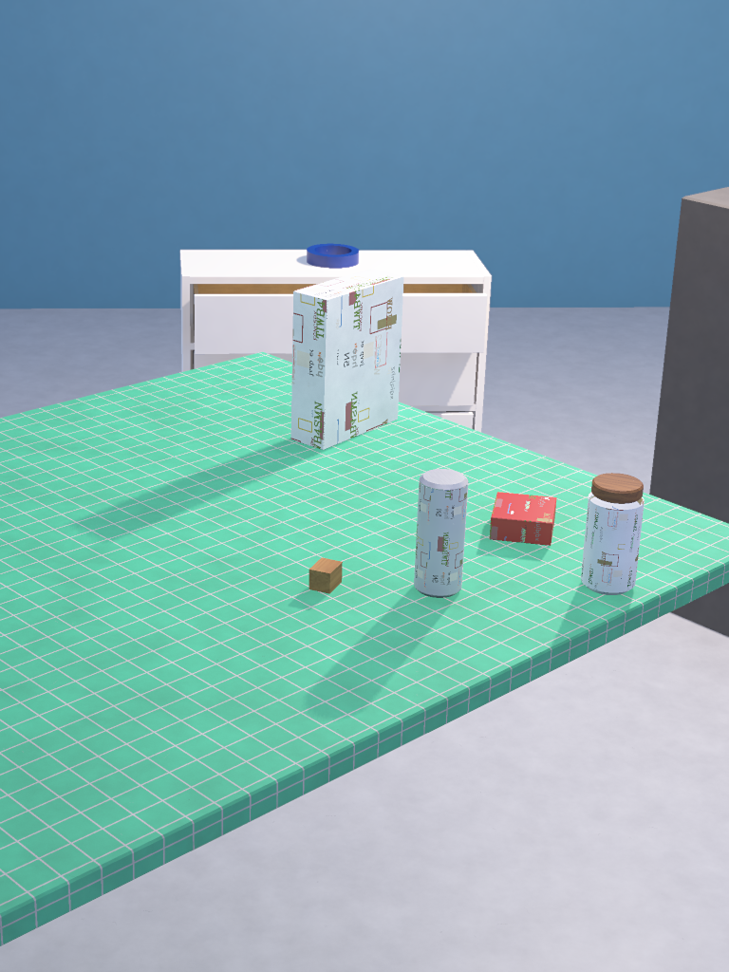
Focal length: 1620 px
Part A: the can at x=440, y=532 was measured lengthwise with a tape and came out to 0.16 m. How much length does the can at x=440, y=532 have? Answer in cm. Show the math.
Real size = 16.0 cm (from the question)
There's nothing to calculate: the length is 16.0 cm.
